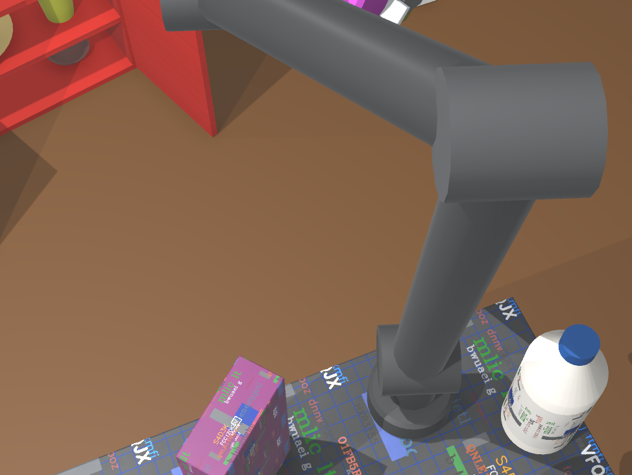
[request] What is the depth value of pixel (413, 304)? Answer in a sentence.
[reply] The distance between the lens and pixel (413, 304) is 66.1 cm.
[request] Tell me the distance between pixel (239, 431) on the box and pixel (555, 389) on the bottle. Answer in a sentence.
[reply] The distance from pixel (239, 431) on the box to pixel (555, 389) on the bottle is 25.8 cm.
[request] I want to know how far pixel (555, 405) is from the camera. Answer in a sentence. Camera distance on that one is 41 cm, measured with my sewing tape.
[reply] Pixel (555, 405) has a depth from the camera of 41 cm.
